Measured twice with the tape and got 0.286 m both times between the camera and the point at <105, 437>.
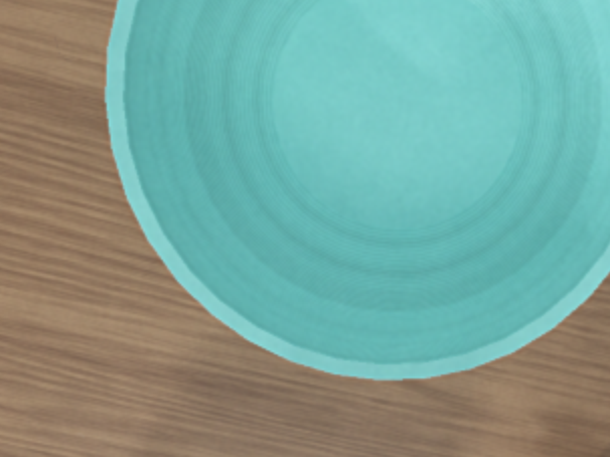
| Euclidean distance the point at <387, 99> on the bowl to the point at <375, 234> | 0.035 m. |
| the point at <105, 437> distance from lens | 0.286 m. |
